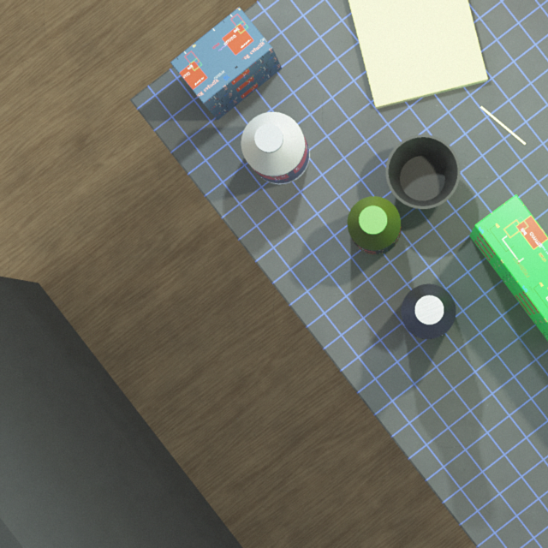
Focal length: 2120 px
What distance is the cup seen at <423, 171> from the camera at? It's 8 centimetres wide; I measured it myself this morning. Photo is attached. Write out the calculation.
True size ~ 8.0 cm (your figure)
Edges: (385, 171), (460, 171)
Size in the image = 460 - 385 = 75 px
Distance = focal length * true size / size in the image = 2120 * 8.0 / 75 = 226.1 cm
